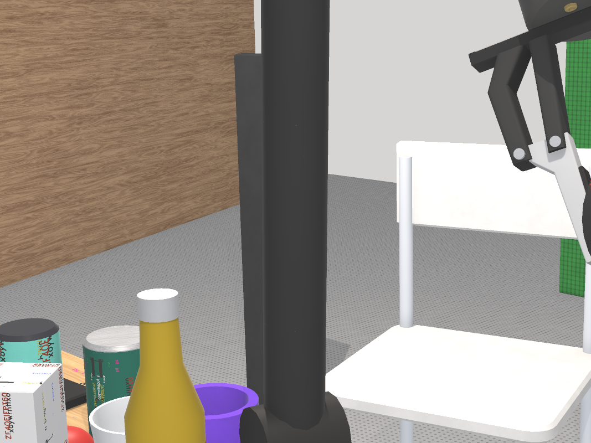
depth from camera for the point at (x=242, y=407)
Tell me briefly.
Maybe 99.8 centimeters.
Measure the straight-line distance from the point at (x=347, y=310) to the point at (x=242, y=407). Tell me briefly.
About 282.2 centimeters.
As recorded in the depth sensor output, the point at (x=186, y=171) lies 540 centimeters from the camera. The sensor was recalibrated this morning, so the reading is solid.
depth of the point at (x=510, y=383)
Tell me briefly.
The camera is 183 centimeters from the point at (x=510, y=383).
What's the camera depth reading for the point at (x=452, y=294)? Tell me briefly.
399.8 centimeters from the camera.
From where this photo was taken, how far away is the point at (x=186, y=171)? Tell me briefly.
That's 540 centimeters.
